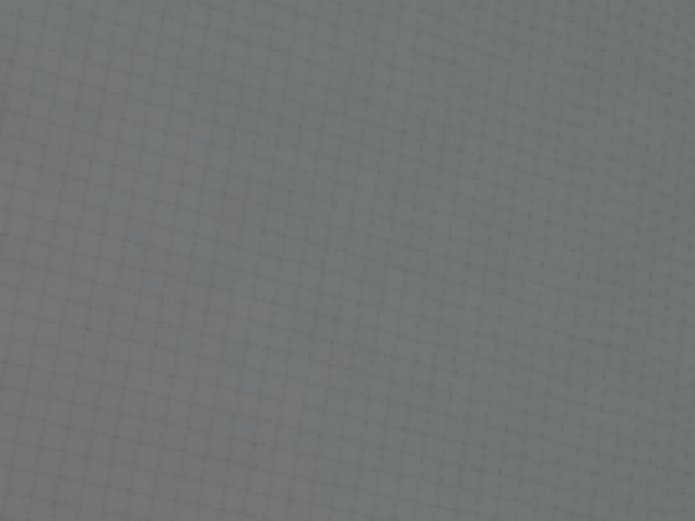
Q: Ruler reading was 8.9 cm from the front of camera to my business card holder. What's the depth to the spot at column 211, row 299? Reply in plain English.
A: The spot at column 211, row 299 sits about 112 cm away.
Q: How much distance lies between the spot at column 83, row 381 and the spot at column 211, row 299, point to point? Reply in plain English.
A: My estimate is 11 cm.
